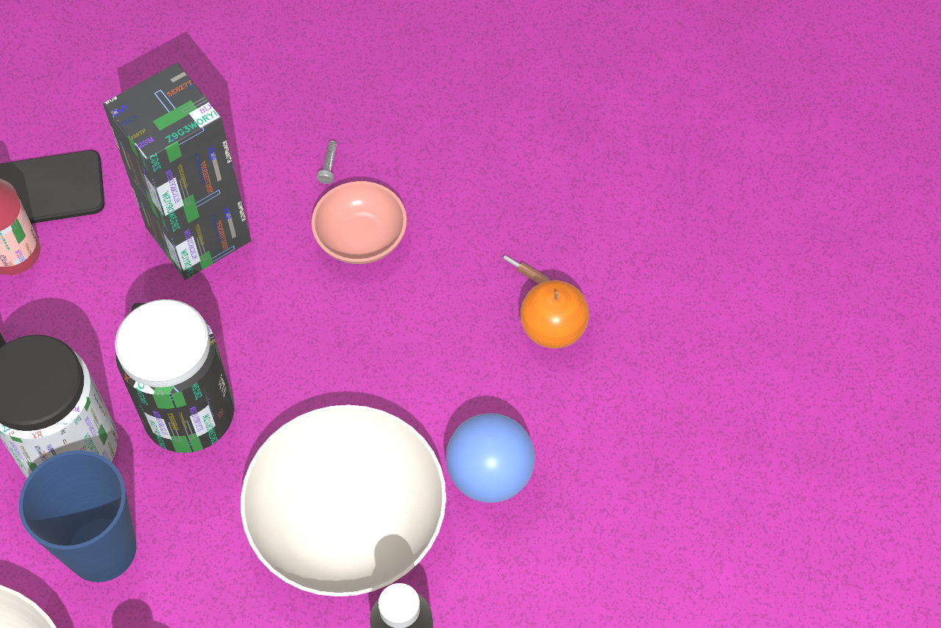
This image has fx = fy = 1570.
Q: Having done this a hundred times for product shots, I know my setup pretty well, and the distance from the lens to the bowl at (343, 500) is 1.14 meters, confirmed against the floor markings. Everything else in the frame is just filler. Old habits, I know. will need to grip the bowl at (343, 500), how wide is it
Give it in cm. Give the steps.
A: Distance ≈ 114.0 cm (as stated)
Edges: (241, 500), (445, 500)
Size in pixels = 445 - 241 = 204 px
Real size = distance · size in pixels / focal length = 114.0 · 204 / 1570 = 14.8 cm
